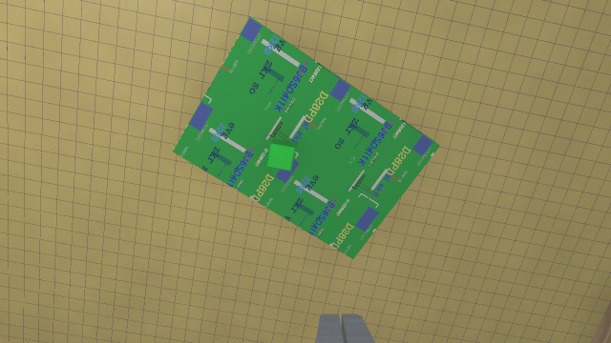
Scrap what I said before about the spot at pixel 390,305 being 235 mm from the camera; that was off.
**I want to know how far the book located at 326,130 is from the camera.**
381 mm

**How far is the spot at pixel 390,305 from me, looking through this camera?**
465 mm

